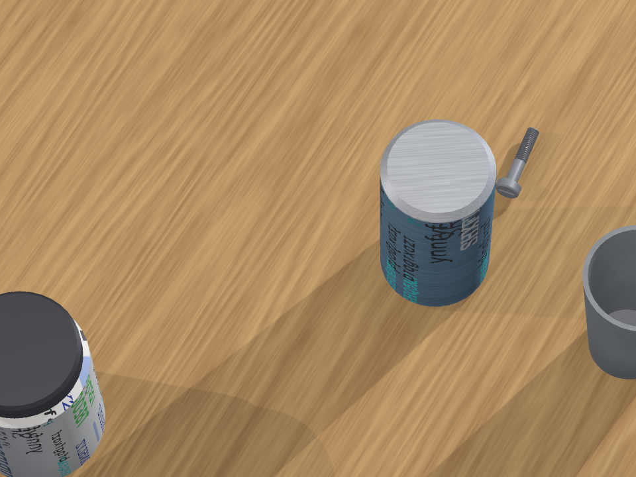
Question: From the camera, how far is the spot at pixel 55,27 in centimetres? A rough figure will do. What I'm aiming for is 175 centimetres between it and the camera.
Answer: I'd estimate 161 centimetres.

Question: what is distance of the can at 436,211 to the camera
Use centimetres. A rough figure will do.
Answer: Roughly 141 centimetres.

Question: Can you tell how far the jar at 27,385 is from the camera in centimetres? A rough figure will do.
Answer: 138 centimetres or so.

